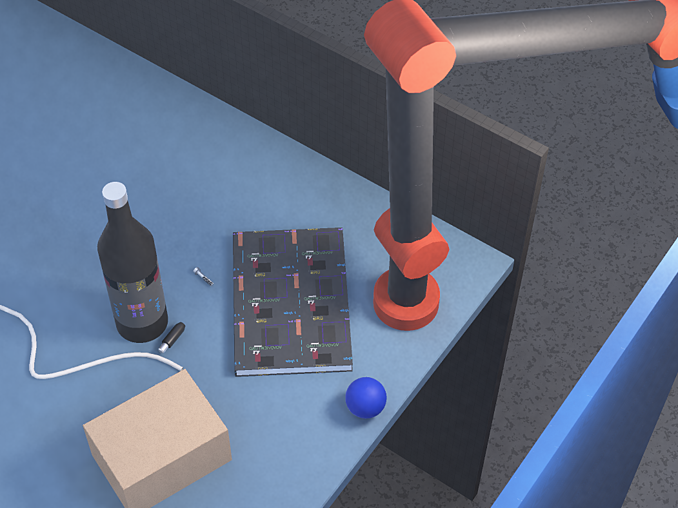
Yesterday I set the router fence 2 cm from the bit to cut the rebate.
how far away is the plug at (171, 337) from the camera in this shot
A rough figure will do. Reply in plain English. It's about 186 cm away.
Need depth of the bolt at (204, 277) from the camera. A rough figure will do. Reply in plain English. 193 cm or so.
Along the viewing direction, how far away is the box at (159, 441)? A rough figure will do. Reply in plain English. 168 cm from the camera.
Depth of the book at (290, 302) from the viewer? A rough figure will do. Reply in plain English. About 189 cm.
